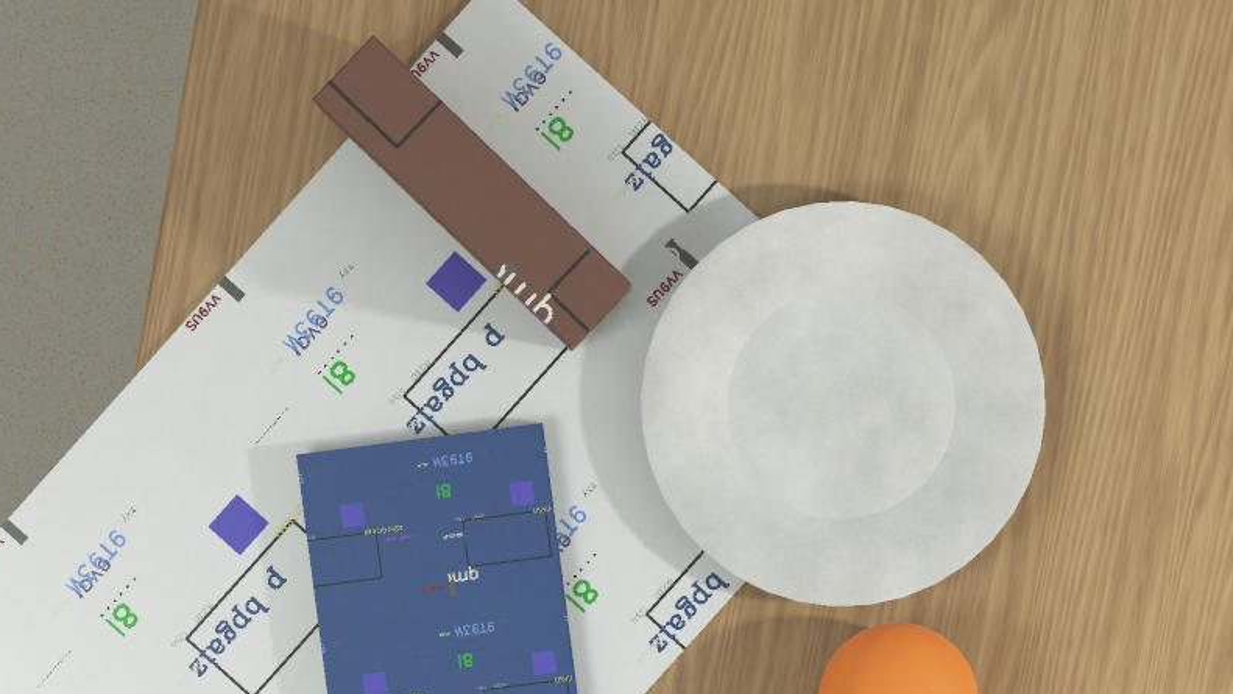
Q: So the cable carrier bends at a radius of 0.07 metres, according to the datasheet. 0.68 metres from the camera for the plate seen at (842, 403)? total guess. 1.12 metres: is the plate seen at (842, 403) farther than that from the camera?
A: yes
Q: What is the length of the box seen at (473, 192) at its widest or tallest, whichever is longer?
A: Roughly 0.17 metres at its longest.
